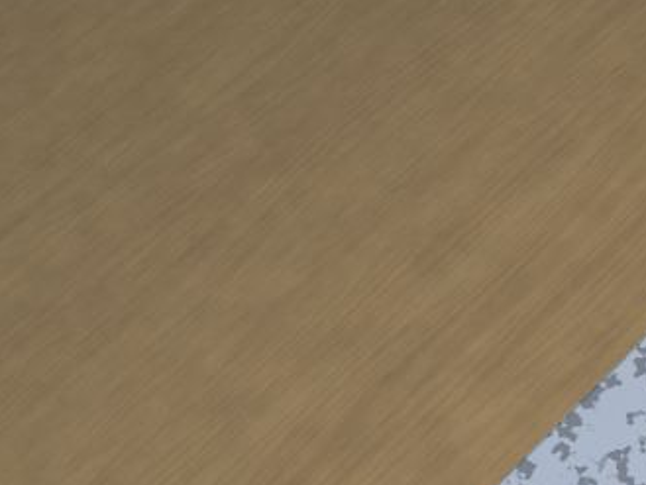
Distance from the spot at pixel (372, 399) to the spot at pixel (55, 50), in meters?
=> The distance is about 1 m.
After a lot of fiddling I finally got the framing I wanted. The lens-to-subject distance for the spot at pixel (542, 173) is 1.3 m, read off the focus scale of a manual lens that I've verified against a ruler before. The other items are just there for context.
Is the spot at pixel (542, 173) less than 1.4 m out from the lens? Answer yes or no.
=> yes
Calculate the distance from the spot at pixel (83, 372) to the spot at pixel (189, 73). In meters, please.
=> Straight line: 0.6 m.
